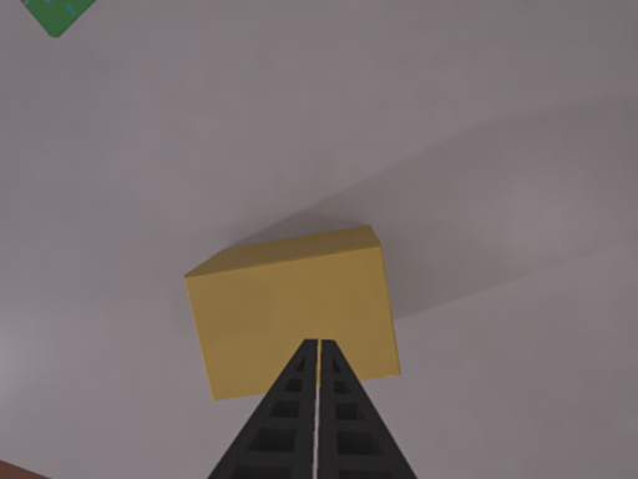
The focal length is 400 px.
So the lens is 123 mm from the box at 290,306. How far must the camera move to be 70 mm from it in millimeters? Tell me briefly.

That would be 53 mm.

